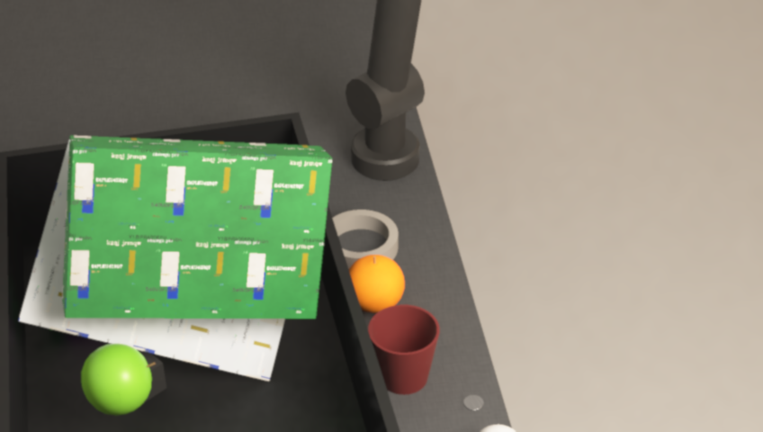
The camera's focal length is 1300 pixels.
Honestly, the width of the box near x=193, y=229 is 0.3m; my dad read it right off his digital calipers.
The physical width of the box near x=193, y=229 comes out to 0.3m.
